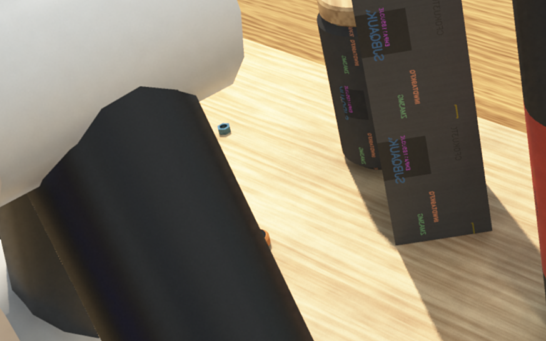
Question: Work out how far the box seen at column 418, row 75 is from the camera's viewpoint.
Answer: ~892 mm

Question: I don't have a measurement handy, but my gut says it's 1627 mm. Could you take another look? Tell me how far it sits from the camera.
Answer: ~892 mm

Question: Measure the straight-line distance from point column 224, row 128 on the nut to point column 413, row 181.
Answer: ~232 mm

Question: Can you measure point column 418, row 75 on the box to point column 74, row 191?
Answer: ~443 mm

